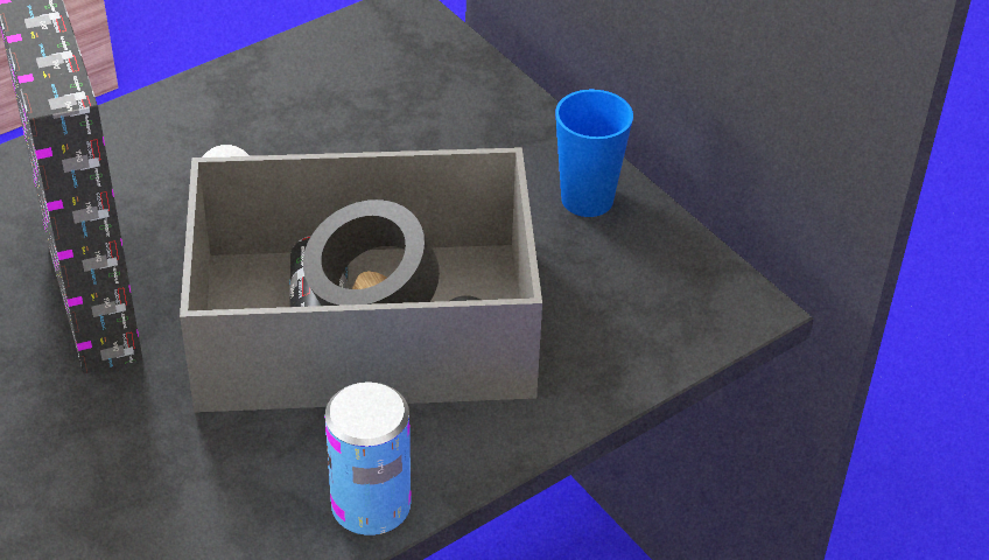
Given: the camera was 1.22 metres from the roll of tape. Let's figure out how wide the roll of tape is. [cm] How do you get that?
Depth ≈ 122.0 cm (given)
Edges: (305, 254), (432, 249)
Span in the image = √((432 - 305)² + (254 - 249)²) = 127 px
Focal length ≈ 1730 px
True span = depth × span in the image / focal length = 122.0 × 127 / 1730 = 9.0 cm
